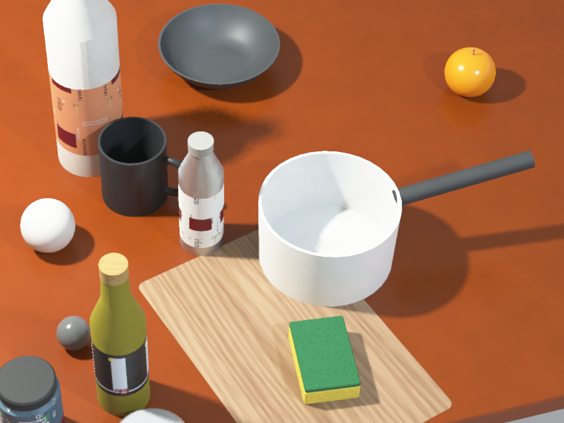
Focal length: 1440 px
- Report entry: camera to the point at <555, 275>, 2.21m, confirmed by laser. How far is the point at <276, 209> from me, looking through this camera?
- about 2.24m
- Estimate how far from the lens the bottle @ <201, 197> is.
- about 2.11m
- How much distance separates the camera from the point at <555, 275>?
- 2.21m
